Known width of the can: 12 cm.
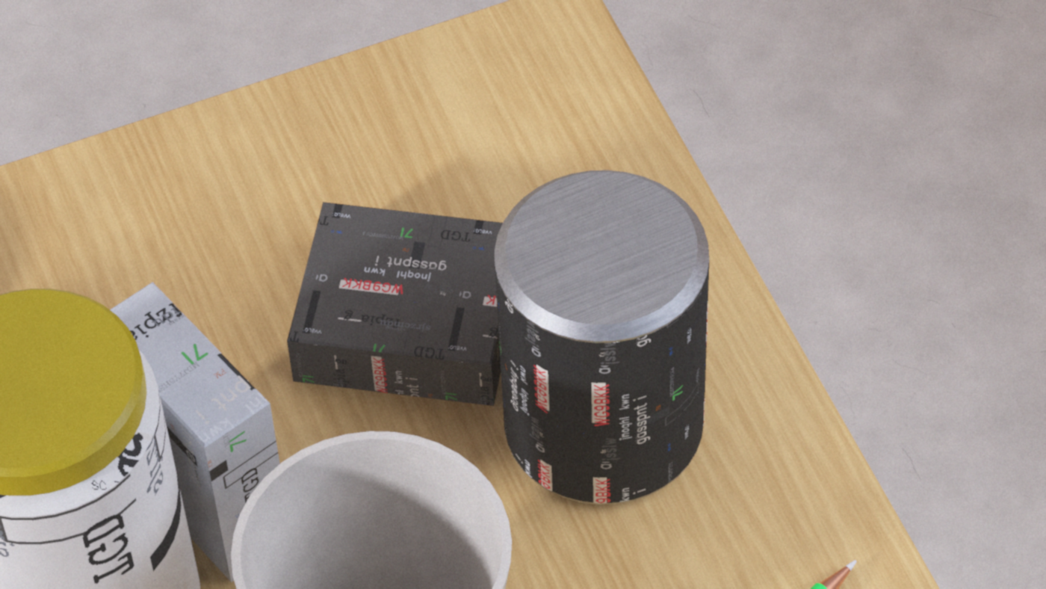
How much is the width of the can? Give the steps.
Physical size ≈ 12.0 cm, as given
There's nothing to calculate: the width is 12.0 cm.
